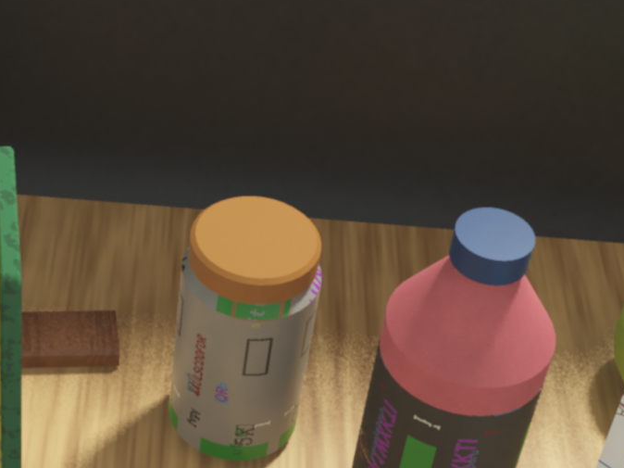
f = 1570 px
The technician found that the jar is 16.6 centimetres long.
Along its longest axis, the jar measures 16.6 centimetres.
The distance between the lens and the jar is 88.1 centimetres.
